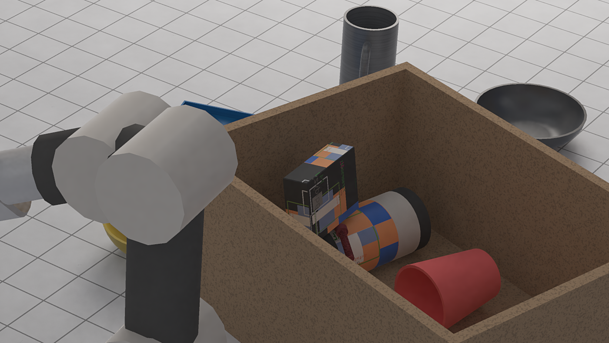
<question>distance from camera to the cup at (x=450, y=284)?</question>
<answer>6.1 ft</answer>
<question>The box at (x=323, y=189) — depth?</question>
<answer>6.2 ft</answer>
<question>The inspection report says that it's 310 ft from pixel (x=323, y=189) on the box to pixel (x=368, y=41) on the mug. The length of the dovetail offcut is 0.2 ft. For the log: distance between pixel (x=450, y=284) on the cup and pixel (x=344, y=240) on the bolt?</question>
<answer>0.4 ft</answer>
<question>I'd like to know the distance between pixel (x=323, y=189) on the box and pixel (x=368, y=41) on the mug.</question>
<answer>I think there's been a mix-up: it looks like 1.3 ft, not 310 ft.</answer>
